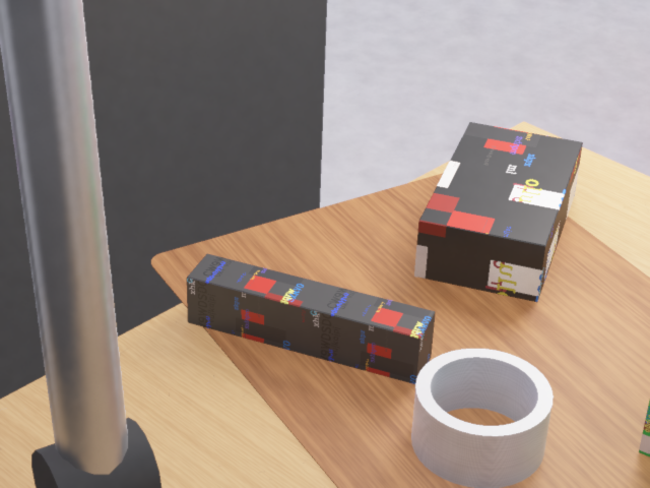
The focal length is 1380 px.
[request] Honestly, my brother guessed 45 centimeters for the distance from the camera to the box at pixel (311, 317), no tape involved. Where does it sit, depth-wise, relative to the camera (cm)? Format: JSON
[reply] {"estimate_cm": 105.2}
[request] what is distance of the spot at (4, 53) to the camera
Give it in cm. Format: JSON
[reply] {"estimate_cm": 66.3}
